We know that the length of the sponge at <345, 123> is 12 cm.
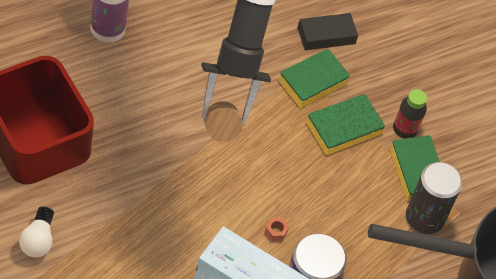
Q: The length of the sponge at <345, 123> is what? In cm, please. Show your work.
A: True size: about 12.0 cm, as given
No estimate is needed, so the answer is 12.0 cm.
